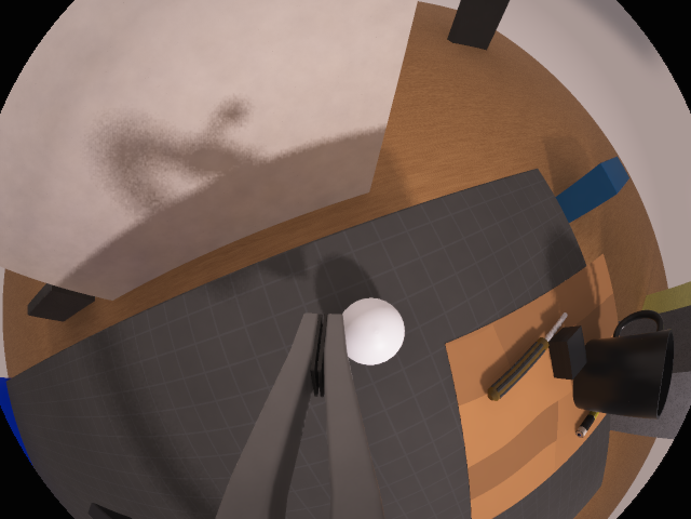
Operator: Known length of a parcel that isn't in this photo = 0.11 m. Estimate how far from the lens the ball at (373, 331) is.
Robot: The ball at (373, 331) sits about 0.114 m away.
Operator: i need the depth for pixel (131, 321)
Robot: It's 0.139 m away.
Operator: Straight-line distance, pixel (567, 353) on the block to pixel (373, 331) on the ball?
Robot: Around 0.187 m.
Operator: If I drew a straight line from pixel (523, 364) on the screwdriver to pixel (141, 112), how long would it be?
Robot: Approximately 0.599 m.
